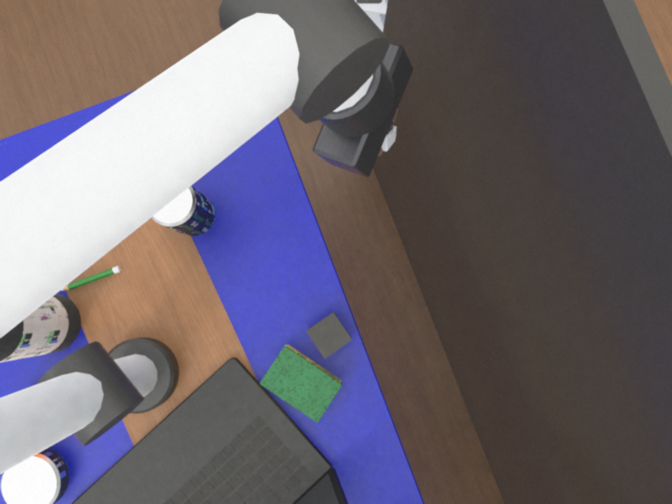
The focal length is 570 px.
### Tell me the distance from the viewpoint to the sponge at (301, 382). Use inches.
31.7 inches

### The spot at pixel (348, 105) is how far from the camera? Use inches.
17.7 inches

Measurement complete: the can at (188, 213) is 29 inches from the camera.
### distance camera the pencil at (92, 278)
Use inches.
33.2 inches

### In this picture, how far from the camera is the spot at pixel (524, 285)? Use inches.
30.8 inches

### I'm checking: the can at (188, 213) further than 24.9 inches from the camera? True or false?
True

